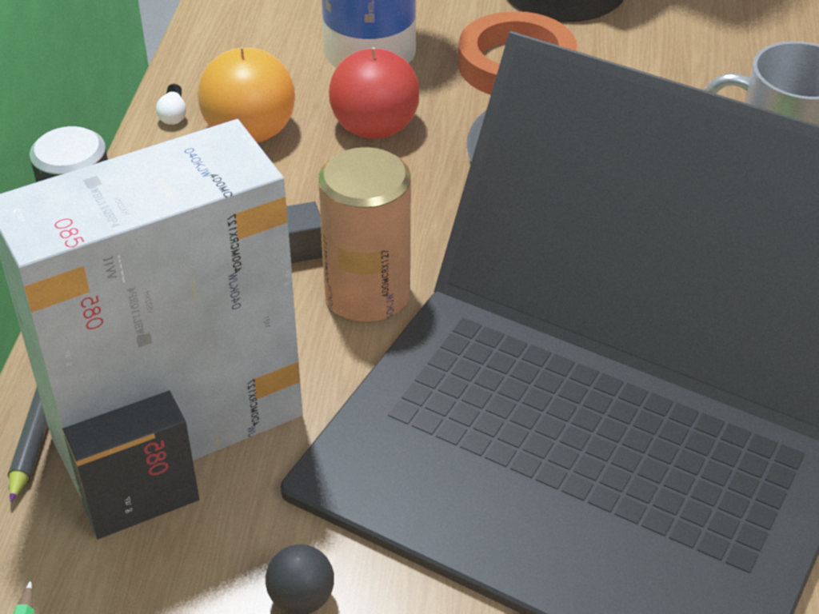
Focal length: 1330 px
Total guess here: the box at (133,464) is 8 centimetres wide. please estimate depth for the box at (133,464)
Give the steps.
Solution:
Real size: about 7.3 cm
Edge pixels: (78, 484), (189, 444)
Size in pixels = sqrt((189 - 78)^2 + (484 - 444)^2) = 118 px
Distance = focal length * real size / size in pixels = 1330 * 7.3 / 118 = 82.3 cm
